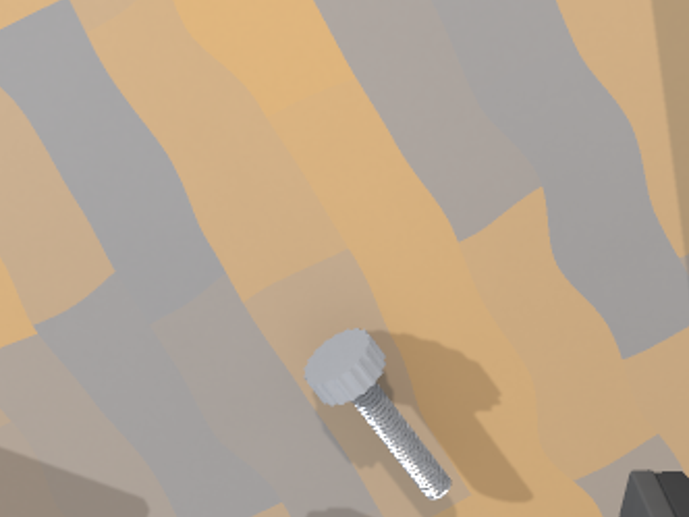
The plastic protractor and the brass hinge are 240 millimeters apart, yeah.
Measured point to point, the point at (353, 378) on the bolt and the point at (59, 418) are 39 millimeters apart.
